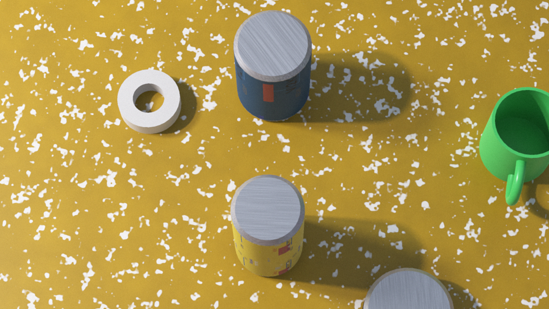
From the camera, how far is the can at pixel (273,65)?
111.2 cm
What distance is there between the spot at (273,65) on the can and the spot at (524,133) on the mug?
27.5 cm
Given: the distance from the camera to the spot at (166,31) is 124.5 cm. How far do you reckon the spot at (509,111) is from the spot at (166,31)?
36.3 cm
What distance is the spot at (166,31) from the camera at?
124.5 cm
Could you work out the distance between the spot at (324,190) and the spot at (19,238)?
30.4 cm
